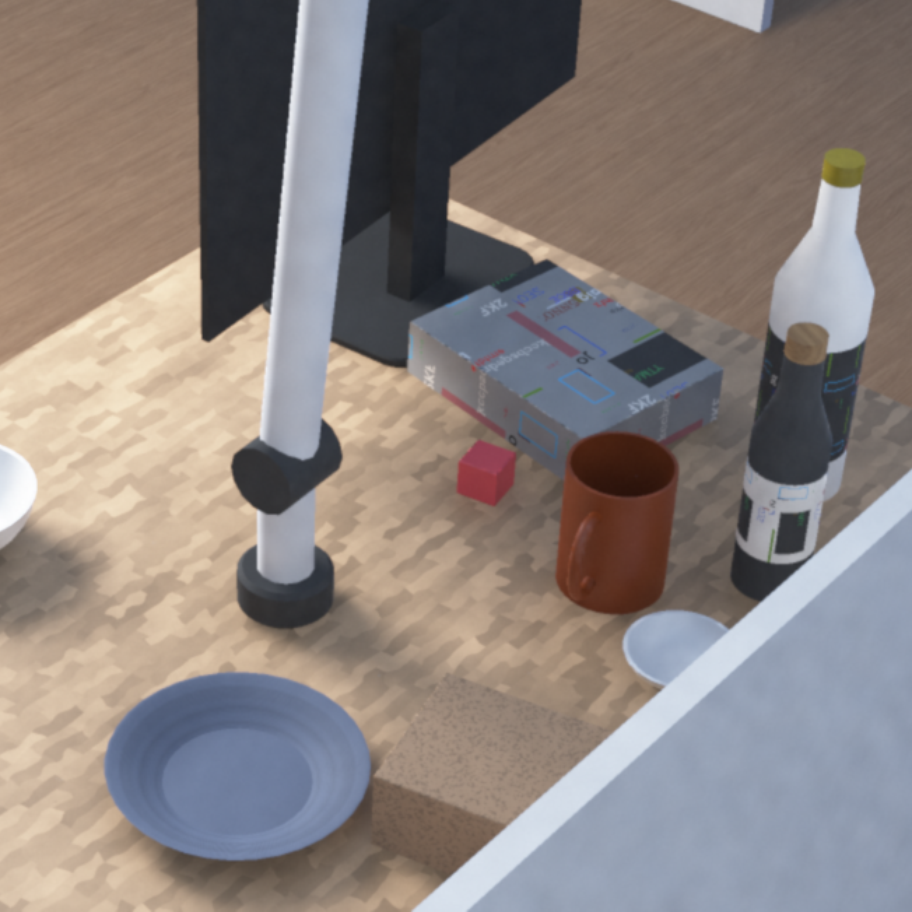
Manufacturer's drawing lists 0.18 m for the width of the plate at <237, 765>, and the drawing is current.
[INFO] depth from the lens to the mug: 1.84 m
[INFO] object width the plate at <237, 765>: 0.18 m
